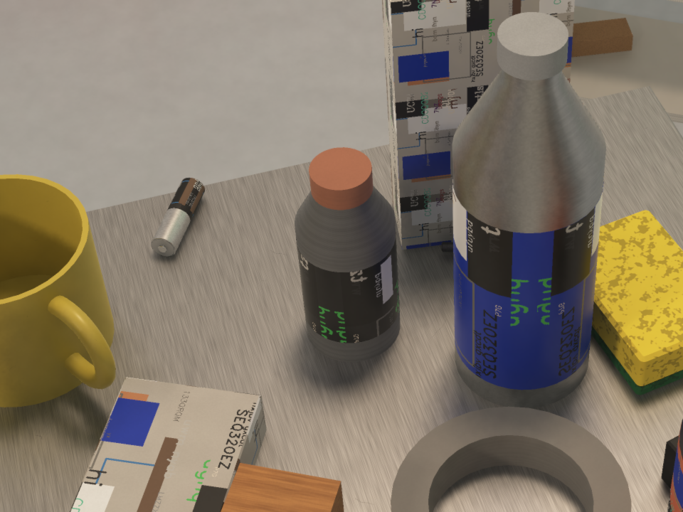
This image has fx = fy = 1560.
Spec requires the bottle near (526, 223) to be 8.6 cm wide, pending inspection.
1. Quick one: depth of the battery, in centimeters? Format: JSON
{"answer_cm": 86.2}
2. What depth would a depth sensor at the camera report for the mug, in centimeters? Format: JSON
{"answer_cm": 74.6}
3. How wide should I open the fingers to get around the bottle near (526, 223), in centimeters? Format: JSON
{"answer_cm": 6.7}
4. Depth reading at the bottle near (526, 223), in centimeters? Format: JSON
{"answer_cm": 68.9}
